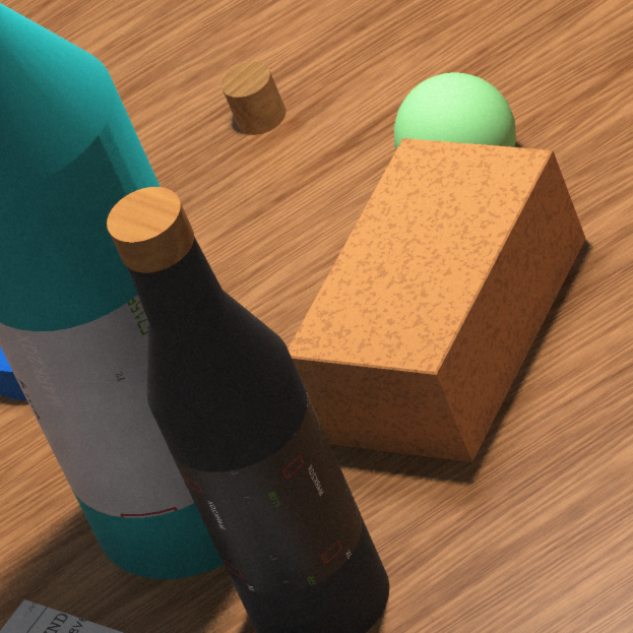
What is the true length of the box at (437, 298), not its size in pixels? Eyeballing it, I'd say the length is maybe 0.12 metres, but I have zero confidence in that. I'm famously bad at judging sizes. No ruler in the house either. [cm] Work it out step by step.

Depth ≈ 195.4 cm
Edges: (358, 447), (510, 148)
Size in pixels = √((510 − 358)² + (447 − 148)²) = 335 px
Focal length ≈ 4530 px
Physical size = depth × size in pixels / focal length = 195.4 × 335 / 4530 = 14.5 cm
